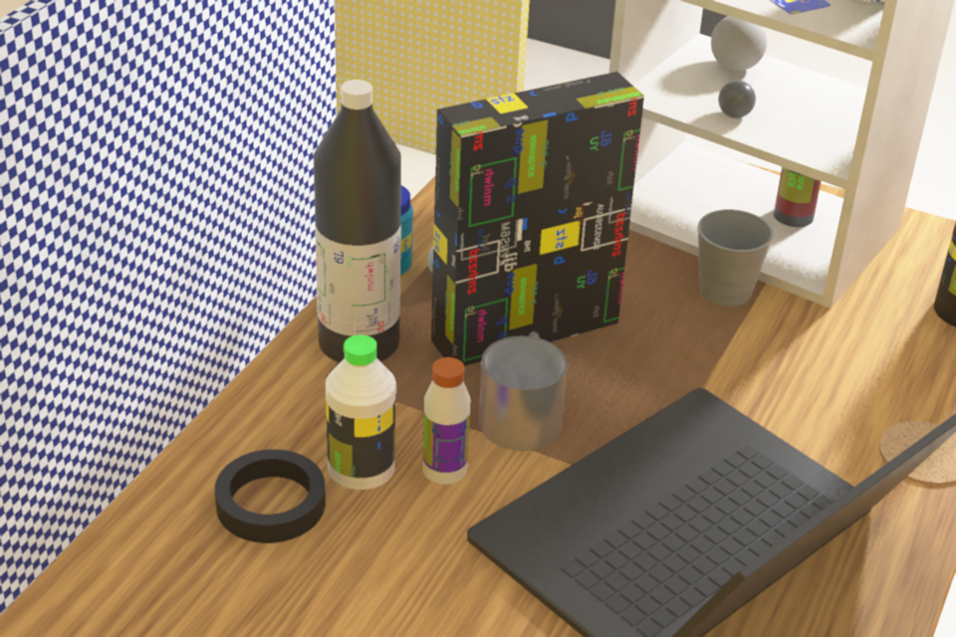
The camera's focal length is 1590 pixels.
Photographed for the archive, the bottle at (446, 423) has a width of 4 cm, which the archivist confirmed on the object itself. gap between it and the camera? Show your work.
Actual span ≈ 4.0 cm, as given
Endpoints: (424, 420), (469, 420)
Span in pixels = 469 − 424 = 45 px
Depth = focal length × actual span ÷ span in pixels = 1590 × 4.0 ÷ 45 = 141.3 cm
